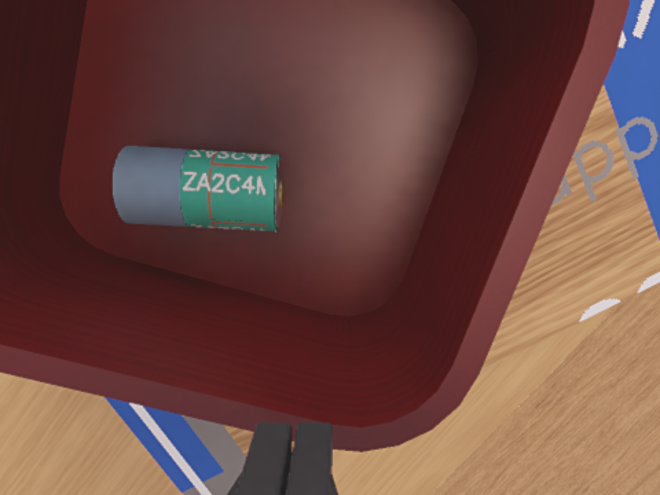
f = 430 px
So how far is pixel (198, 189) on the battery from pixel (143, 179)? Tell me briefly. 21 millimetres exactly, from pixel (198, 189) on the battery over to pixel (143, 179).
Straight line: 21 millimetres.
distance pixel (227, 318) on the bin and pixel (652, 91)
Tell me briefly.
It comes to 219 millimetres.
